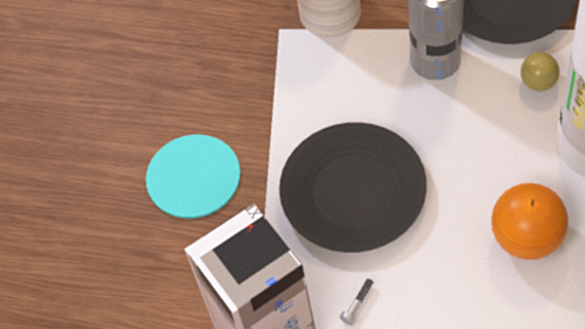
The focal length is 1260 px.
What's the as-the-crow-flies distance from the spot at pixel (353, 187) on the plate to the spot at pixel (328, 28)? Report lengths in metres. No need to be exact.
0.18
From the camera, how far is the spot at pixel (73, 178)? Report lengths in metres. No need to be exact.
1.26
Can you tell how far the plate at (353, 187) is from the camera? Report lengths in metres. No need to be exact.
1.22
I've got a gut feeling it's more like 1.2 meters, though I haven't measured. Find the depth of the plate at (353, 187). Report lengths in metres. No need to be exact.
1.22
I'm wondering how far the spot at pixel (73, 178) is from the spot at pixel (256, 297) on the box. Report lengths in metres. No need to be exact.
0.35
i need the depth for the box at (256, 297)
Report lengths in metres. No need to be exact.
0.98
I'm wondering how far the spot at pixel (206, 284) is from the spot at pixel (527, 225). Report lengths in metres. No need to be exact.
0.3
